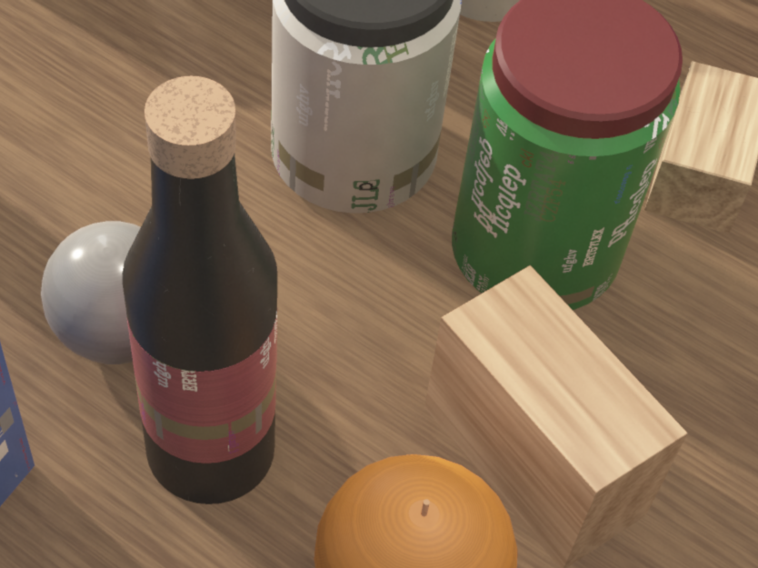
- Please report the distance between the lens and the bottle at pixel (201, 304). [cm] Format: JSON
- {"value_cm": 54.2}
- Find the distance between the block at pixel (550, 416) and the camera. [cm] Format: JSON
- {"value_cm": 60.6}
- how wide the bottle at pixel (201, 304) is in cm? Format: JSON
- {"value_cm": 5.8}
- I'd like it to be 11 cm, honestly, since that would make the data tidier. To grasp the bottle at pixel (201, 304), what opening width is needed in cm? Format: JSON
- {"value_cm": 5.8}
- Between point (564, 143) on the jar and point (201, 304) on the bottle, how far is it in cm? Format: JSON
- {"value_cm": 18.1}
